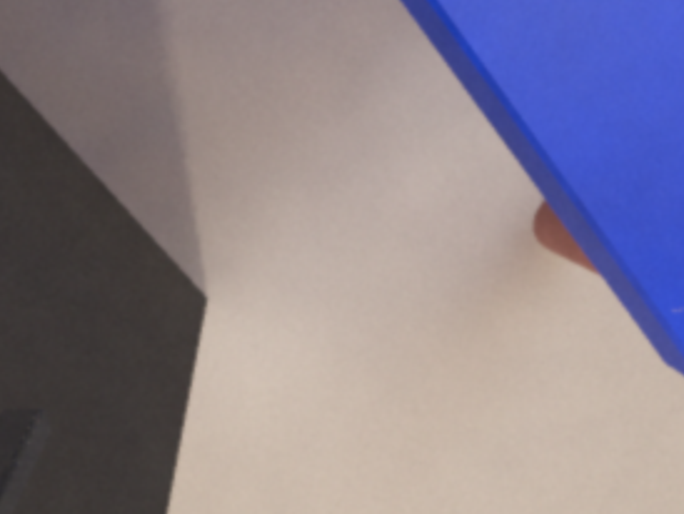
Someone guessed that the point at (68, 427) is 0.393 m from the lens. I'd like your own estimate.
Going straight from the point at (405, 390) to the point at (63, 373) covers 0.666 m.
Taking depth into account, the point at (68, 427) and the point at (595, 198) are 0.377 m apart.
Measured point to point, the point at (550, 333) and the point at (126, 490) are 0.785 m apart.
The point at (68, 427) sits 0.468 m from the camera.
